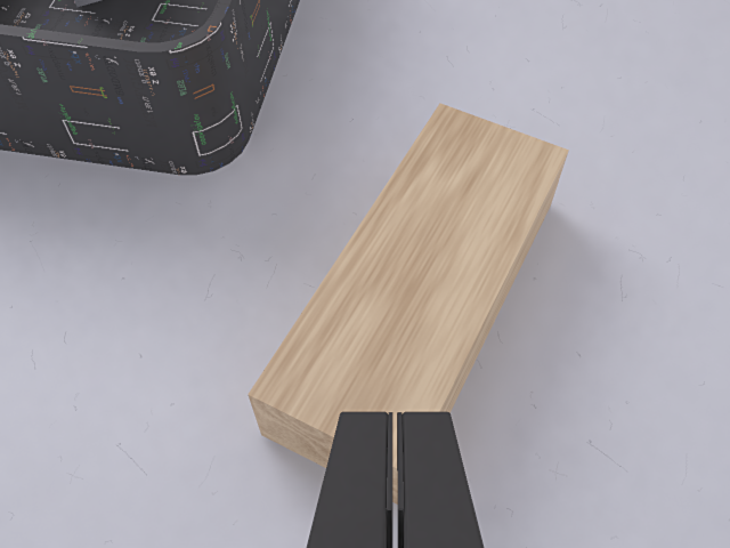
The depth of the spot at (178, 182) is 303 mm.
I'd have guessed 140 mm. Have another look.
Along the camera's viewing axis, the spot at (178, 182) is 303 mm out.
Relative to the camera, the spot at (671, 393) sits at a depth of 250 mm.
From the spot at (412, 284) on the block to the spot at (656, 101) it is 169 mm.
